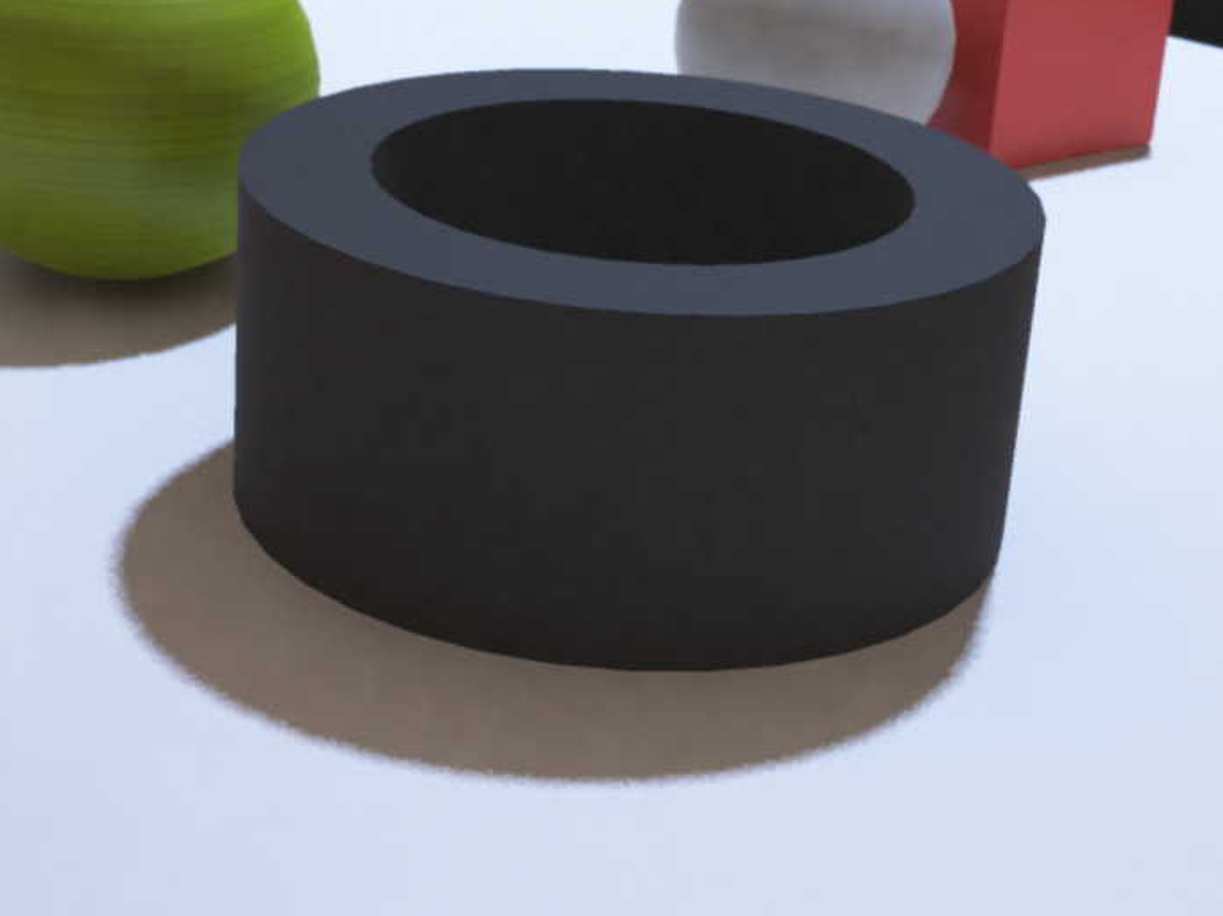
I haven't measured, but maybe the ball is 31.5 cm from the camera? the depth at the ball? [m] 0.487 m, roughly.
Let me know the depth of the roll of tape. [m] 0.306 m from the camera.
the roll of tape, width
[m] 0.105 m or so.
